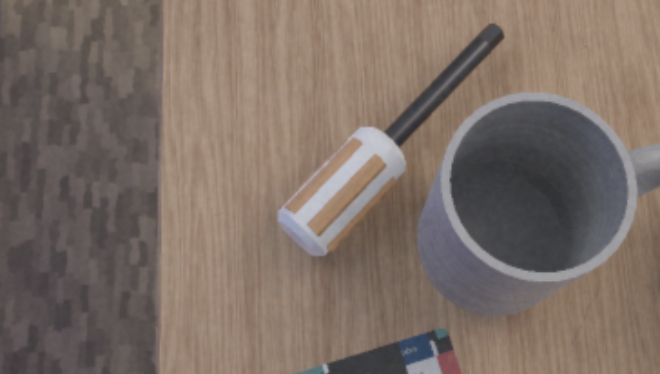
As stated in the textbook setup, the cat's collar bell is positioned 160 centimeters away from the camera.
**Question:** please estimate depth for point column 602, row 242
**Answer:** About 27.2 centimeters

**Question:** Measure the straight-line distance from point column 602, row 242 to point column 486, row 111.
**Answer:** About 6.1 centimeters

